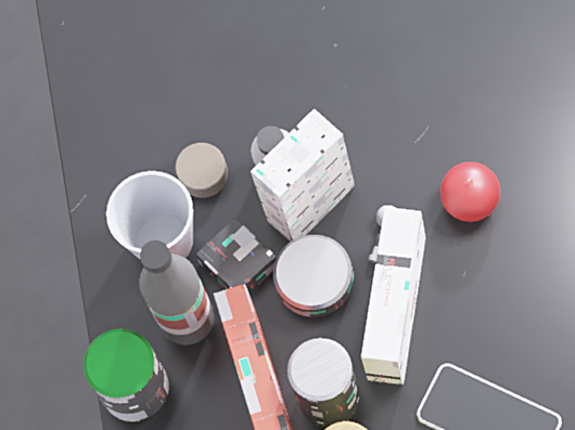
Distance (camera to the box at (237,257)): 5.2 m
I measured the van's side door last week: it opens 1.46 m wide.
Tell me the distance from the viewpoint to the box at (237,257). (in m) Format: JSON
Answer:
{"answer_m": 5.2}
